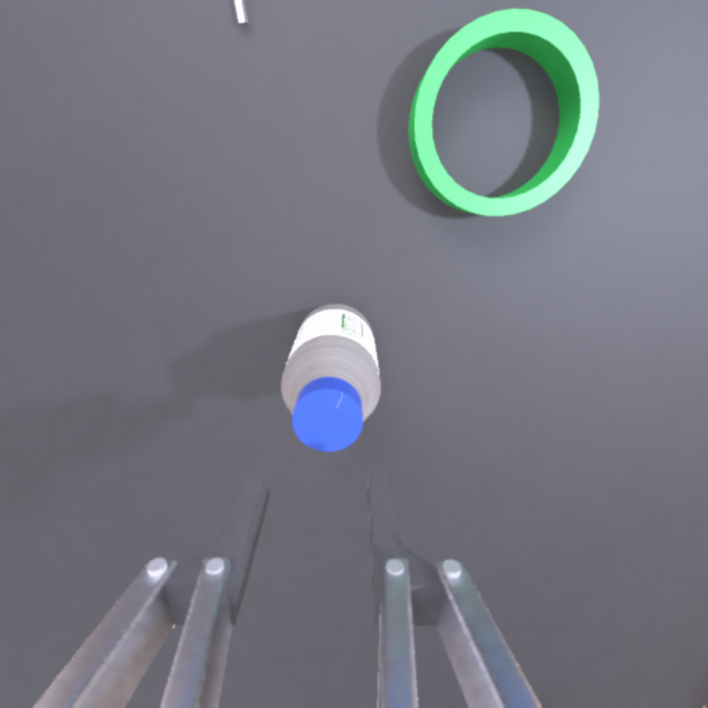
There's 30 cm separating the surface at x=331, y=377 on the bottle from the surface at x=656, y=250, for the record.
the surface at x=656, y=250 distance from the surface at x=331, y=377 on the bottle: 30 cm.
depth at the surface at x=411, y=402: 40.4 cm.
